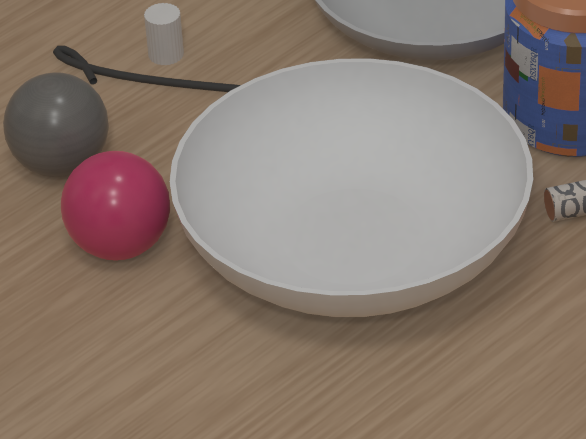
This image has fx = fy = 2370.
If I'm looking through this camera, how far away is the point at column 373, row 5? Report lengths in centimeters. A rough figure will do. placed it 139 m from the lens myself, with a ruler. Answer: About 139 cm, going by the photo. Is 139 m a typo?
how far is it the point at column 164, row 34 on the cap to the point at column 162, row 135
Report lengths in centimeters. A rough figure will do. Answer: 7 cm
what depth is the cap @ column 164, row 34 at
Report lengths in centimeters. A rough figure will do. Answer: 135 cm
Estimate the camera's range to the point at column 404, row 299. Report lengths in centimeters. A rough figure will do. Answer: 115 cm
